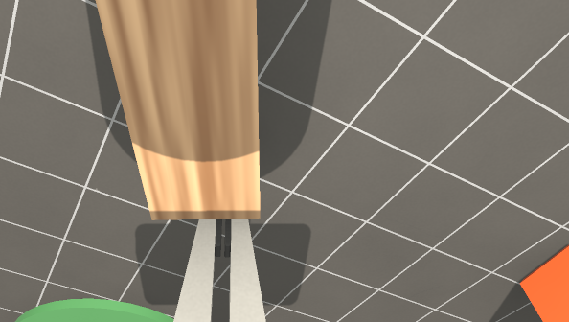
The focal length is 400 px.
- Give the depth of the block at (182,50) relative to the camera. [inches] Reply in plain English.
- The range from the camera to the block at (182,50) is 2.8 inches.
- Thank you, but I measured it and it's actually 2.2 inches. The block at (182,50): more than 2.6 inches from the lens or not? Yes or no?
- No
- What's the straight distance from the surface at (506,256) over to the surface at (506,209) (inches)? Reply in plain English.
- Taking depth into account, the surface at (506,256) and the surface at (506,209) are 0.8 inches apart.
